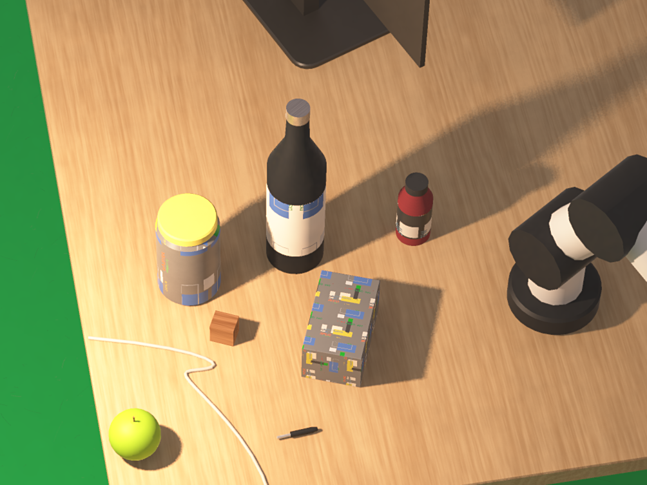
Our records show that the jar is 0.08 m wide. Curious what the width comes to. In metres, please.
0.08
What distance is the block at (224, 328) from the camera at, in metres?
3.71
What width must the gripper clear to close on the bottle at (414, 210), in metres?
0.04
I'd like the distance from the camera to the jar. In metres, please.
3.67
